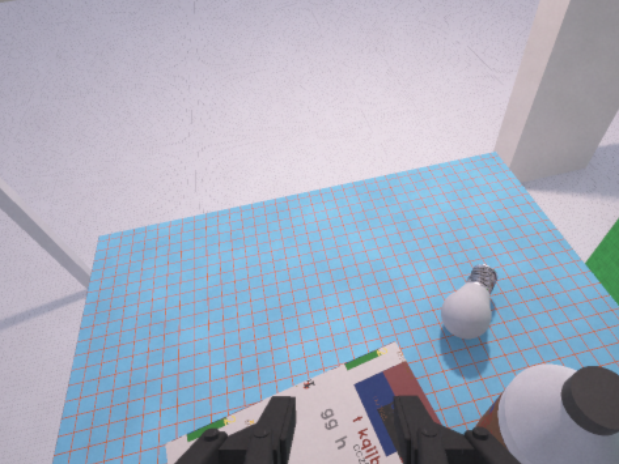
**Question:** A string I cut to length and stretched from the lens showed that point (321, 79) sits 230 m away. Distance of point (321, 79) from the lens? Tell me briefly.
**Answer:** I think there's been a mix-up: it looks like 234 centimetres, not 230 m.

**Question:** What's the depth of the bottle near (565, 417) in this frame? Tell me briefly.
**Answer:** It's 19.4 centimetres away.

